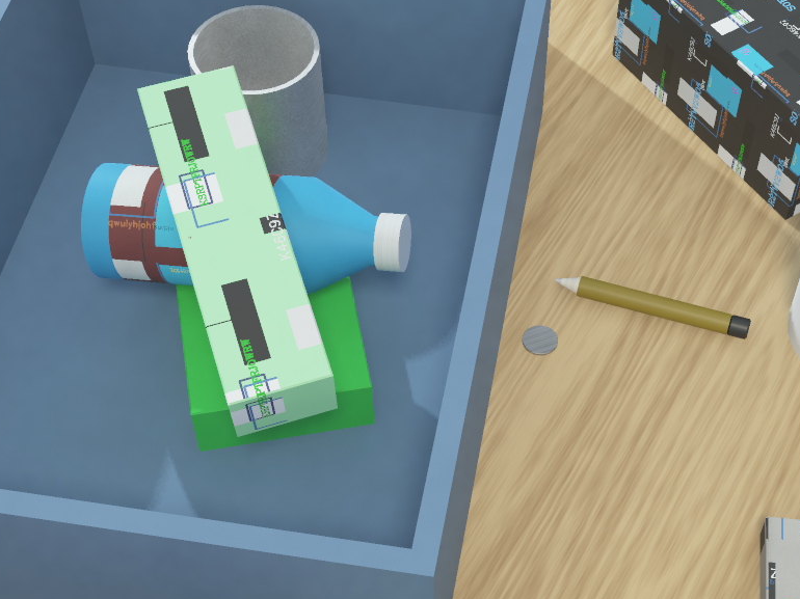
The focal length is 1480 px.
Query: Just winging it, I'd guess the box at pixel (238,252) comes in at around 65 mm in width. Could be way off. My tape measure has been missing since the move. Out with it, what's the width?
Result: My estimate is 48 mm.
